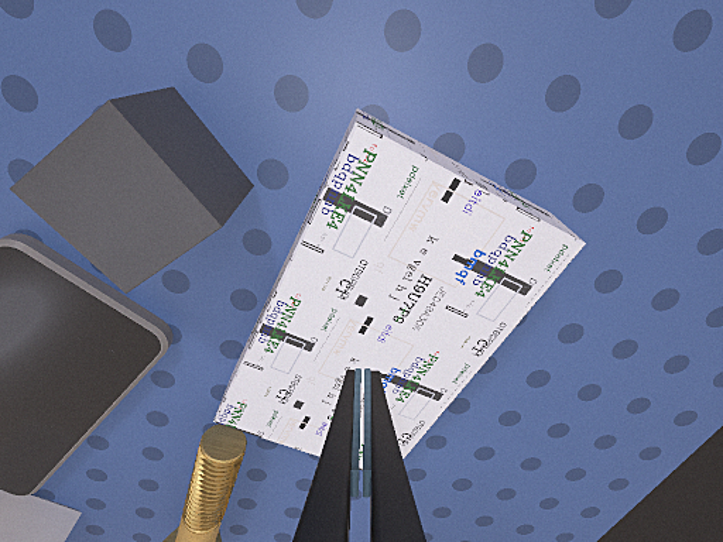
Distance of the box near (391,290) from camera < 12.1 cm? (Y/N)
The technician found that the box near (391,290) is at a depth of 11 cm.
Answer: Y
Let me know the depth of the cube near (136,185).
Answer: ~8.8 cm
